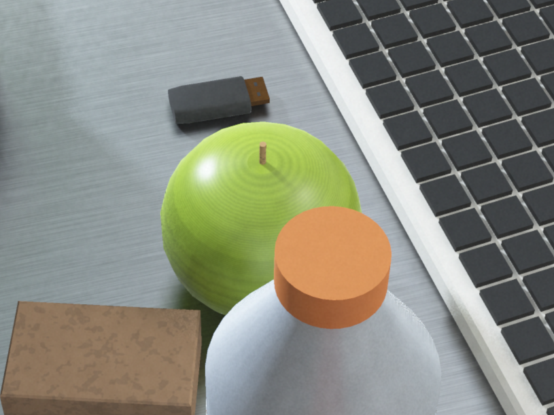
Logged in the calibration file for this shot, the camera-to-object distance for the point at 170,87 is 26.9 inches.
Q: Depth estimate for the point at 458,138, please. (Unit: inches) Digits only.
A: 25.4
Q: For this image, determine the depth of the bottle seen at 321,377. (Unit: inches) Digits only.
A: 15.8
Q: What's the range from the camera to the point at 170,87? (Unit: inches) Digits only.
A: 26.9
